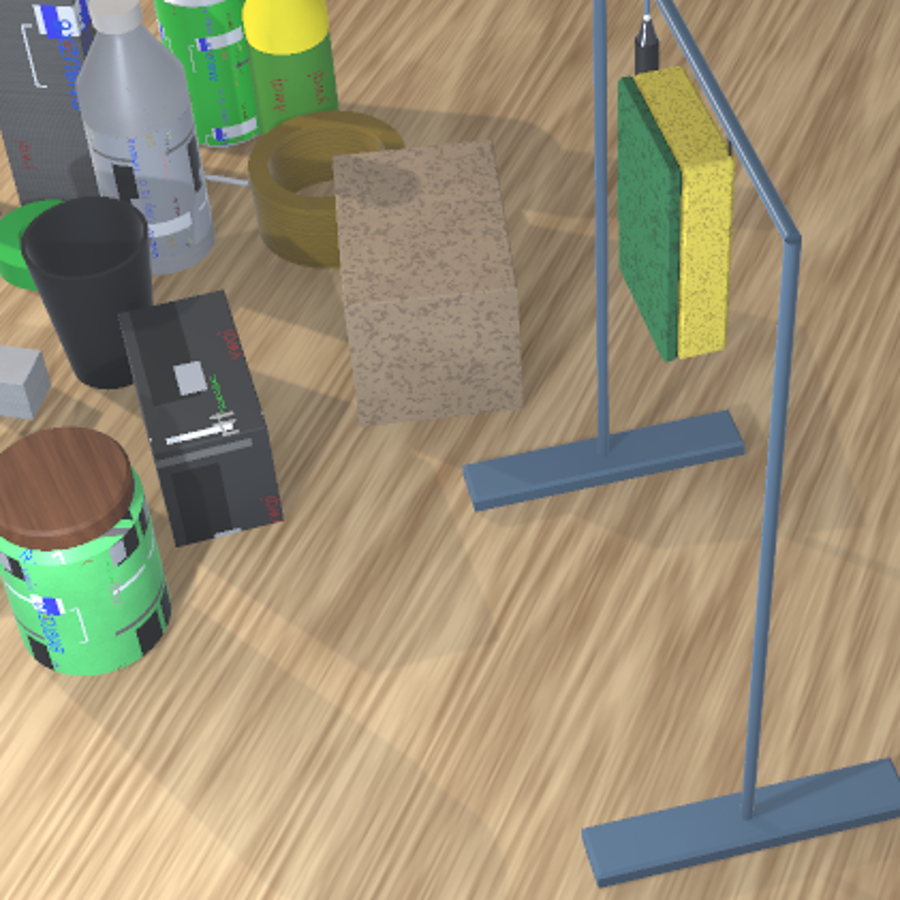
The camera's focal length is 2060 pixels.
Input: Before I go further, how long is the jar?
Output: Estimated 0.133 metres.
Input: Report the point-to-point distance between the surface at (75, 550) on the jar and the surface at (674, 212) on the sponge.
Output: Around 0.384 metres.
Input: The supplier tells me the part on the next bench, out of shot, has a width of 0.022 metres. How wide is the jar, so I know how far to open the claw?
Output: Approximately 0.08 metres.
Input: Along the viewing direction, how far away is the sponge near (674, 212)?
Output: Its depth is about 0.81 metres.
